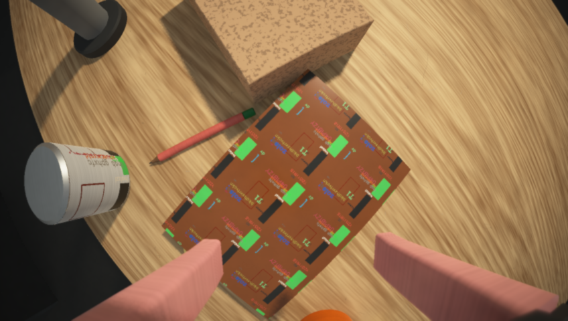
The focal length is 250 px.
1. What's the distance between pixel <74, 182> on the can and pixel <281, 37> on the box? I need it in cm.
21.9 cm
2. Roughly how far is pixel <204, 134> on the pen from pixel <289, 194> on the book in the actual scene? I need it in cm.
10.8 cm
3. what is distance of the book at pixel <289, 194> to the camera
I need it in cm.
24.2 cm
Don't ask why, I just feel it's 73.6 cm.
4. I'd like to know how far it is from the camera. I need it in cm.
24.2 cm
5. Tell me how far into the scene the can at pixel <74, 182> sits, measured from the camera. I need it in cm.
16 cm
